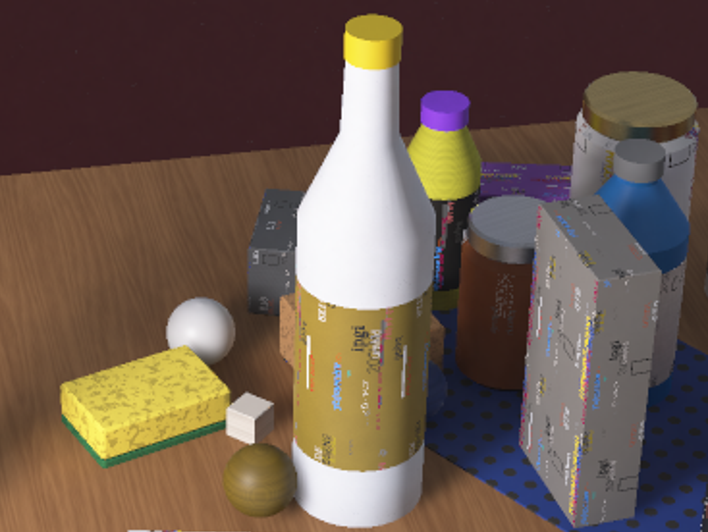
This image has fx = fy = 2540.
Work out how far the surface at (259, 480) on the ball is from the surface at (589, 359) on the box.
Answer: 20 cm
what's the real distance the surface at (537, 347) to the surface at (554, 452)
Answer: 6 cm
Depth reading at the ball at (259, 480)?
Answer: 143 cm
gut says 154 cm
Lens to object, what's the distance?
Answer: 143 cm
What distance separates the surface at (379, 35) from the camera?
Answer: 132 cm
